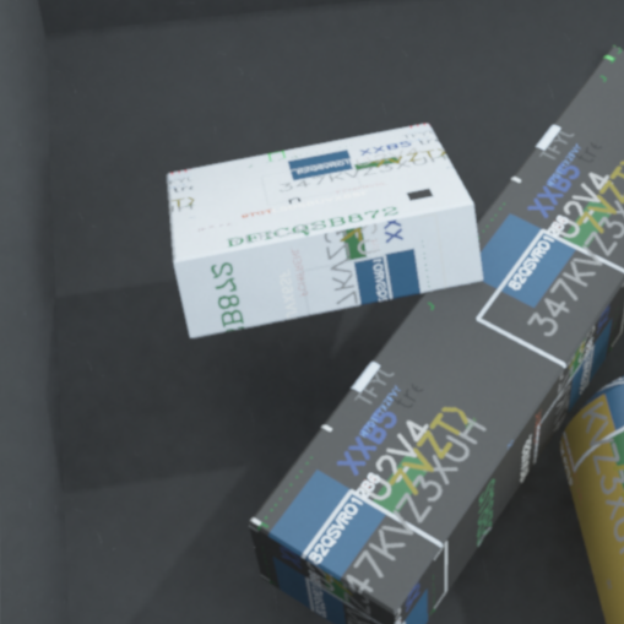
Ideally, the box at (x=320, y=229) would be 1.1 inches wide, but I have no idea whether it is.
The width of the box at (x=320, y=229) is 3.3 inches.
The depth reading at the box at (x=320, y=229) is 16.8 inches.
